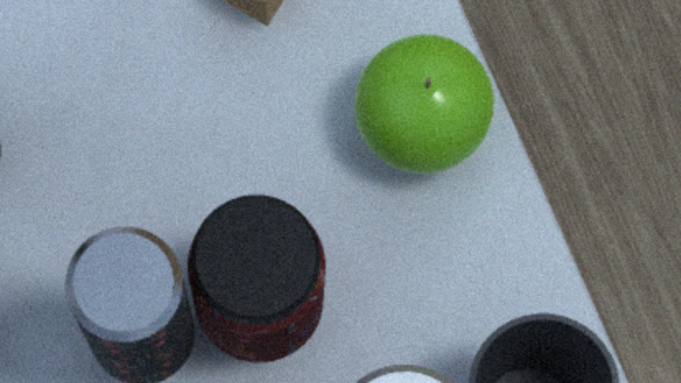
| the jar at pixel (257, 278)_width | 6.4 centimeters |
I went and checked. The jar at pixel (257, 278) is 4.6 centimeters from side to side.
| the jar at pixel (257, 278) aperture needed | 4.6 centimeters |
